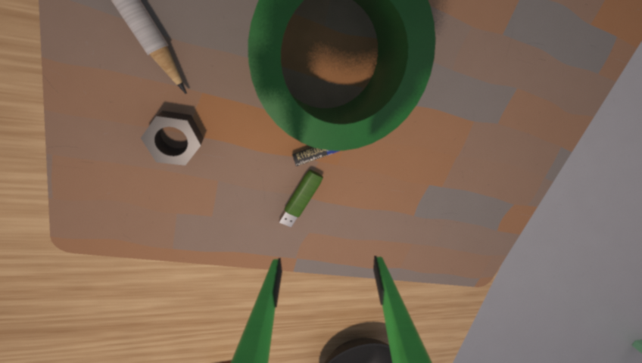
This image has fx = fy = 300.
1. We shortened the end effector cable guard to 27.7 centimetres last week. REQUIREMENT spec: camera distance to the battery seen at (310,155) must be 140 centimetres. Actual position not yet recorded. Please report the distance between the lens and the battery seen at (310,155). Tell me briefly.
The camera sees the battery seen at (310,155) at a depth of 23.7 centimetres.
